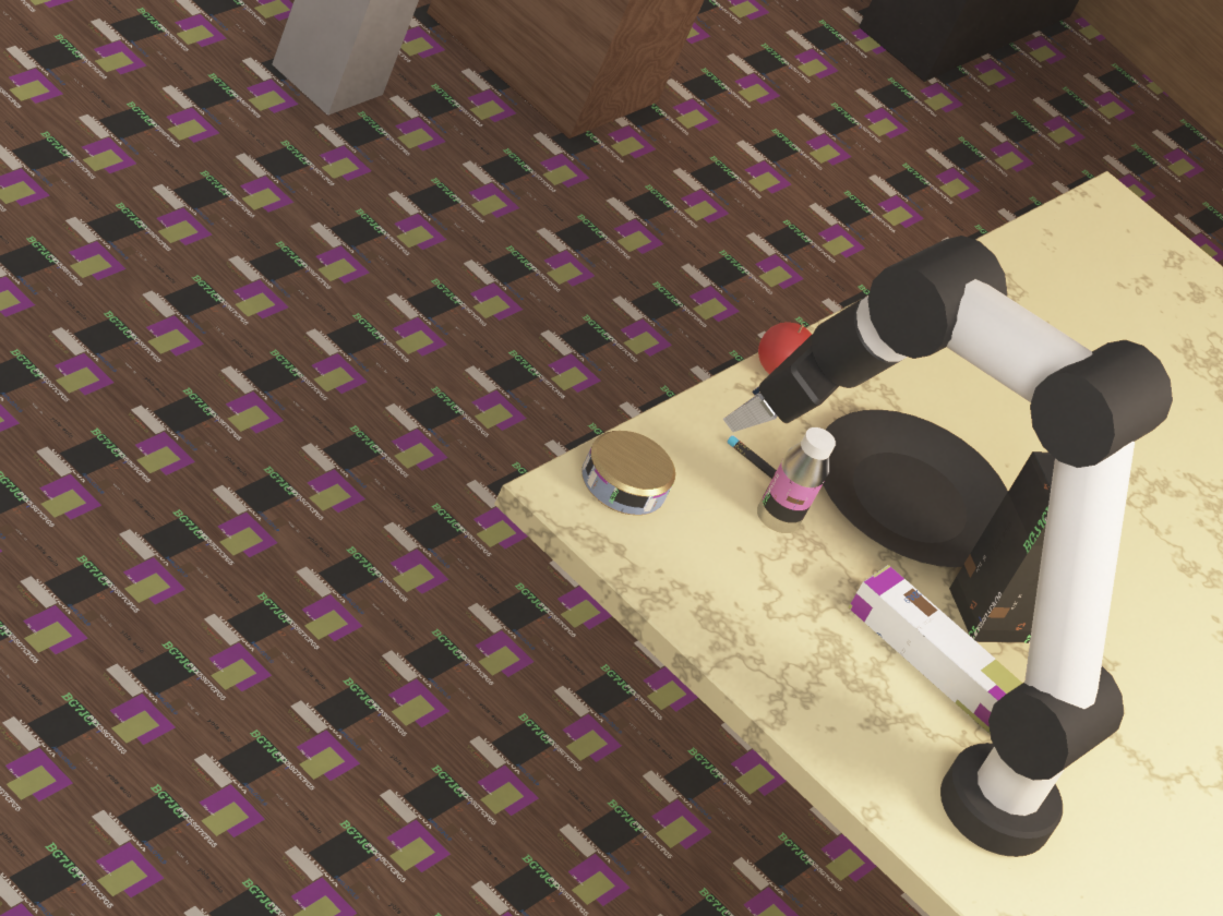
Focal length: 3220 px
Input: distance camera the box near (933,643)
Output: 3.01 m
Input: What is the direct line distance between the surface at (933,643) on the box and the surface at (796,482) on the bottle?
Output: 0.2 m
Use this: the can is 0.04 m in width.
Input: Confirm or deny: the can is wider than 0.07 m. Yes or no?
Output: No
